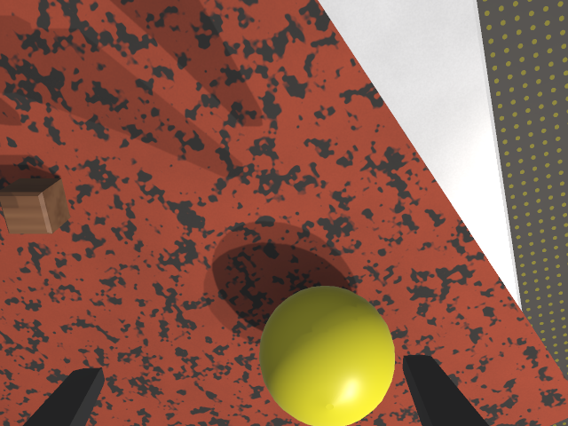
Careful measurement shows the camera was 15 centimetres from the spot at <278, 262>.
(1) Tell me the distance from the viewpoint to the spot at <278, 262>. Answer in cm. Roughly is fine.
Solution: 15
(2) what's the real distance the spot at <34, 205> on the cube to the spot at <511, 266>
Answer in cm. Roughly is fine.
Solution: 15
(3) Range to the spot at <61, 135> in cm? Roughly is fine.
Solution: 14
